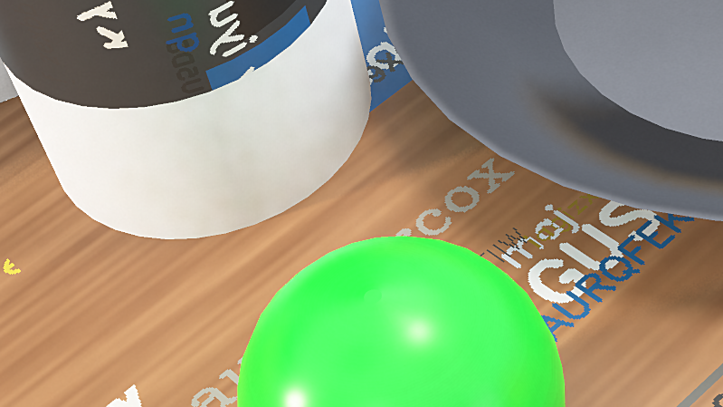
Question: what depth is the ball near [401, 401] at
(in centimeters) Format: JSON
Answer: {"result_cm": 24.9}

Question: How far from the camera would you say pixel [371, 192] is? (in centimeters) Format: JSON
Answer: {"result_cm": 35.2}

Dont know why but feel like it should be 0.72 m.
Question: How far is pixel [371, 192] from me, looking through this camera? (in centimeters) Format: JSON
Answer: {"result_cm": 35.2}

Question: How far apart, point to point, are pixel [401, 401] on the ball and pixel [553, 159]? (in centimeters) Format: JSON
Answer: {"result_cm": 8.6}

